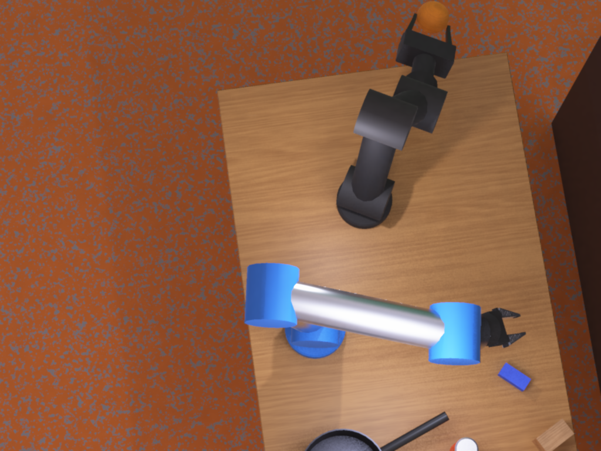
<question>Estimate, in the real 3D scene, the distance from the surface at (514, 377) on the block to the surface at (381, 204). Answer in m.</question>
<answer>I'd say 0.51 m.</answer>
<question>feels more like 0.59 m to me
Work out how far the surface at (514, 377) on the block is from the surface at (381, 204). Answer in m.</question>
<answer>I get 0.51 m.</answer>
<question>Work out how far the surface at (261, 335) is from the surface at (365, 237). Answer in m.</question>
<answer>Estimated: 0.34 m.</answer>
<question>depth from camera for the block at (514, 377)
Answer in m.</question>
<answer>Somewhere near 3.55 m.</answer>
